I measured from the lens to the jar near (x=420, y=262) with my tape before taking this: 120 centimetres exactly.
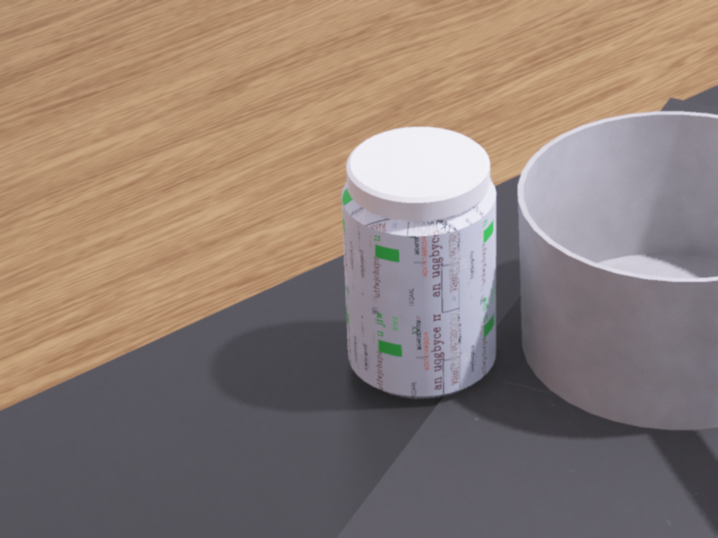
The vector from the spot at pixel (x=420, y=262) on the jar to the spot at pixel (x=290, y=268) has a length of 154 centimetres.
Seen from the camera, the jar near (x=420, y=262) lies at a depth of 120 centimetres.
